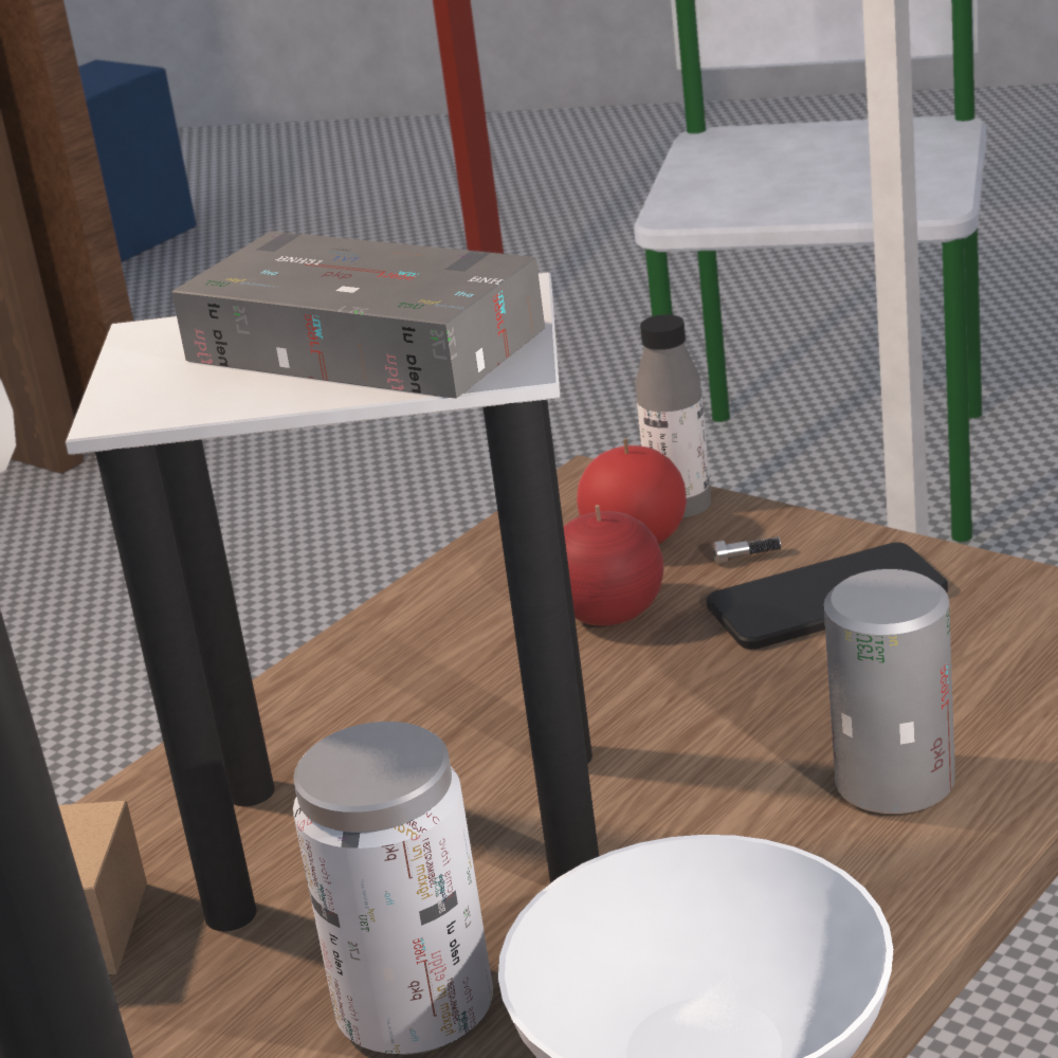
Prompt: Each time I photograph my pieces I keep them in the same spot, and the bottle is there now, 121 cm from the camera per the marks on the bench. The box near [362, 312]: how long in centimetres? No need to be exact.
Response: 15 cm

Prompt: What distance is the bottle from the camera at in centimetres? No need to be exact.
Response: 121 cm

